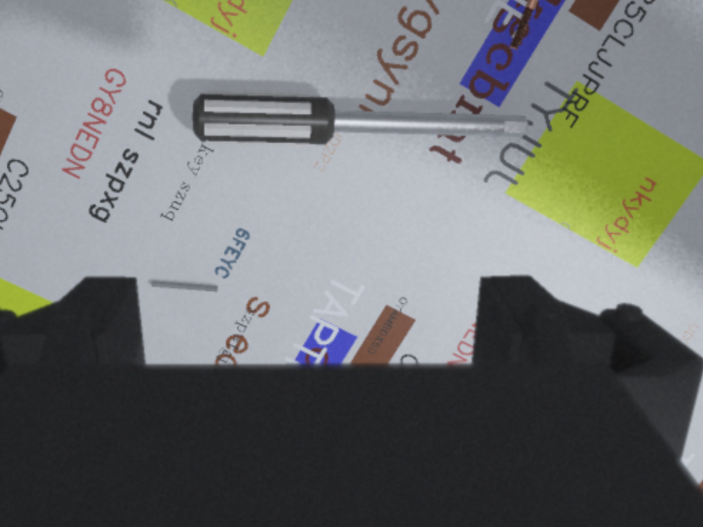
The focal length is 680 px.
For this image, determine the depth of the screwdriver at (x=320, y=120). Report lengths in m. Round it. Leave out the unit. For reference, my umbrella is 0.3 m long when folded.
0.27
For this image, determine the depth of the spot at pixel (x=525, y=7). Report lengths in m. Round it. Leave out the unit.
0.28
